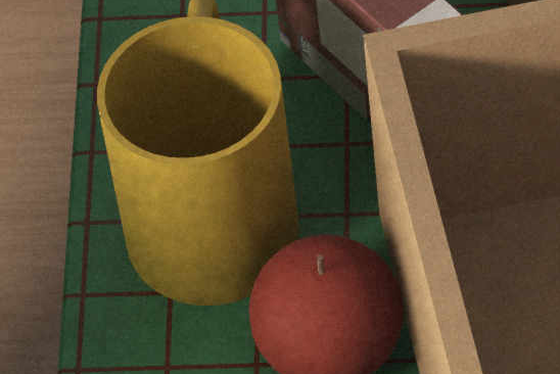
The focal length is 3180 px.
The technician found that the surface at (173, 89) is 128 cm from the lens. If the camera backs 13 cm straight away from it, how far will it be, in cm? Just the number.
141

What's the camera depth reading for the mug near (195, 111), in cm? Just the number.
130

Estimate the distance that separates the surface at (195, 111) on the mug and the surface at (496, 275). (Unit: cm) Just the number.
14

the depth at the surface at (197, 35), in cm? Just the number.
125

